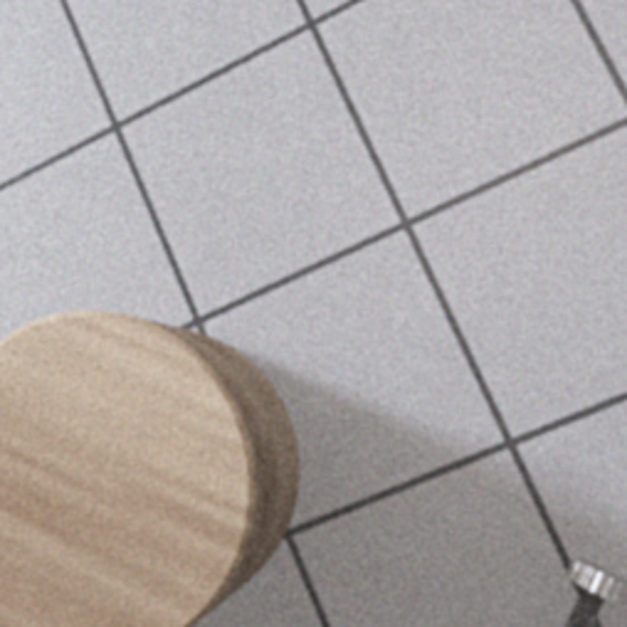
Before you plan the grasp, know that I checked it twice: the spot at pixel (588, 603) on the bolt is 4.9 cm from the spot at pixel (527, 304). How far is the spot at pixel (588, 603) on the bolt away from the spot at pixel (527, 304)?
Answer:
4.9 cm
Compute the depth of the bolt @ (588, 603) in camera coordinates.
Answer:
around 16.3 cm
